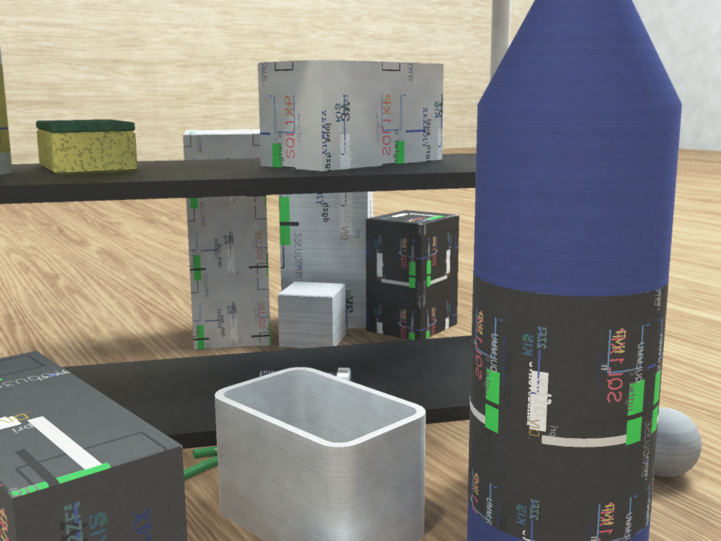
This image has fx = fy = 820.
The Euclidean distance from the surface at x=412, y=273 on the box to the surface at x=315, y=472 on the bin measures 40.4 cm.
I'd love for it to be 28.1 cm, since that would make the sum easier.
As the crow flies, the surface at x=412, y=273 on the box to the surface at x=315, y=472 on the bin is 40.4 cm.
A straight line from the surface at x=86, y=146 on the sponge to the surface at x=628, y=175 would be 38.2 cm long.
